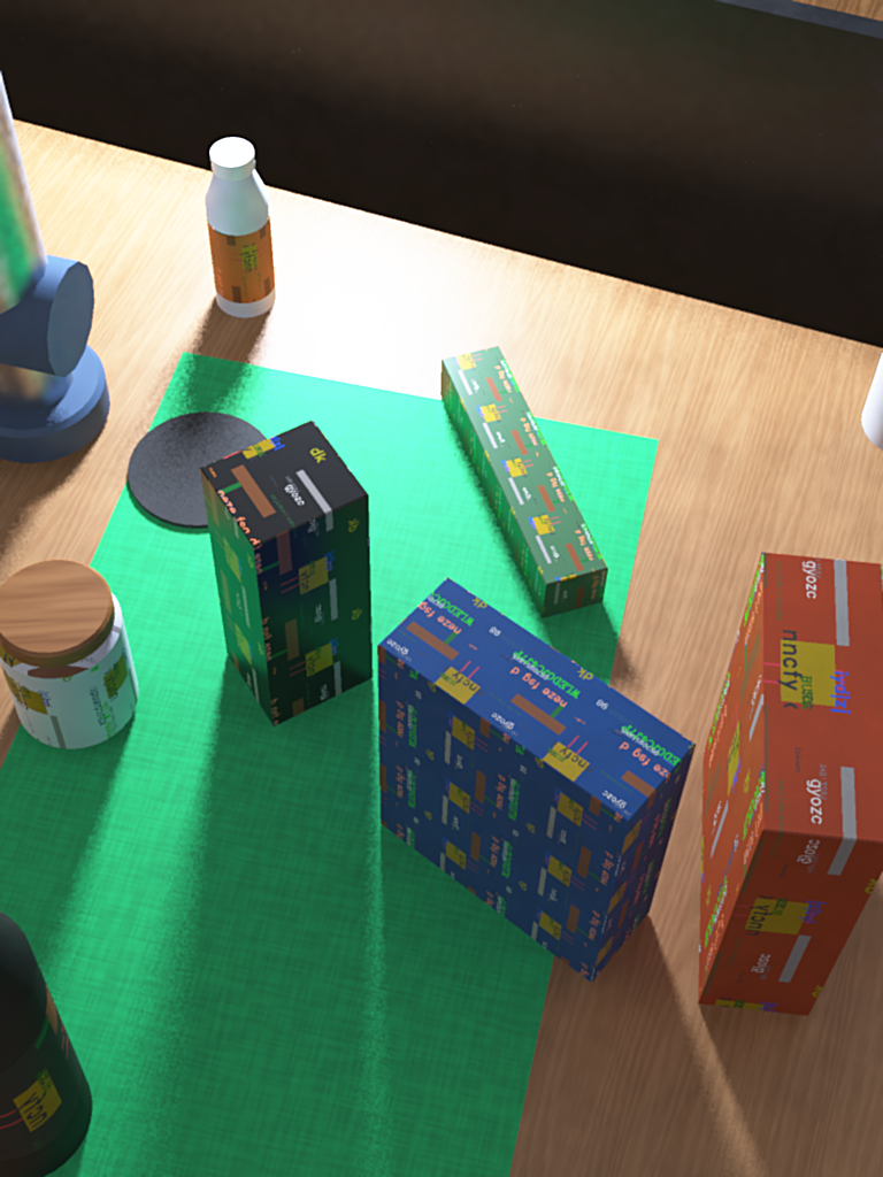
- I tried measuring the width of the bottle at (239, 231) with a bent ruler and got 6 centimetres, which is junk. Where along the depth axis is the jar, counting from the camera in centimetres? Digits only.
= 99
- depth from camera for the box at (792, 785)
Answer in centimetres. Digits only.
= 82
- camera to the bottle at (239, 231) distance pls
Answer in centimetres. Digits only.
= 122
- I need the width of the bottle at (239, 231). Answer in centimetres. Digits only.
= 4
